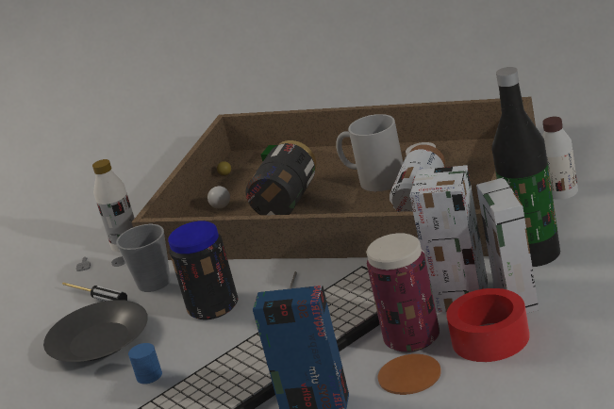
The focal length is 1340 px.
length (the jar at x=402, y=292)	0.16 meters
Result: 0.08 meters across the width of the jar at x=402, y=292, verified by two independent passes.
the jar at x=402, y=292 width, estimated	0.08 meters
